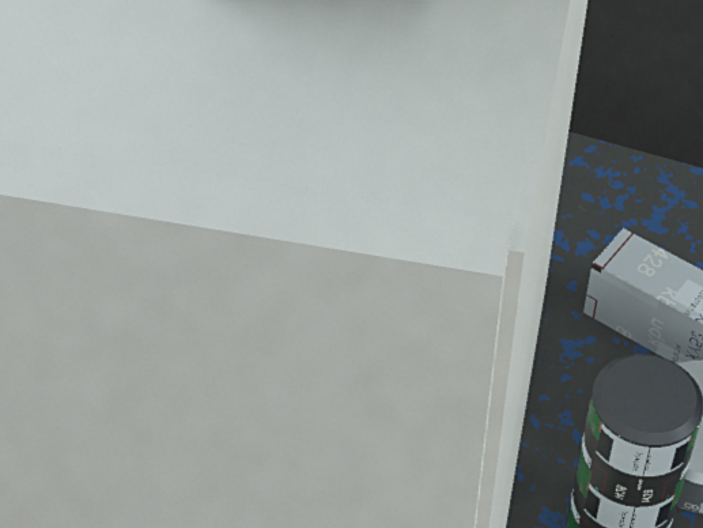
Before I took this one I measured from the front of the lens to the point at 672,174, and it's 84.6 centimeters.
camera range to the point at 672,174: 84.6 centimeters
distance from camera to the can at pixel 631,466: 61.1 centimeters
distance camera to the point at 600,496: 63.6 centimeters
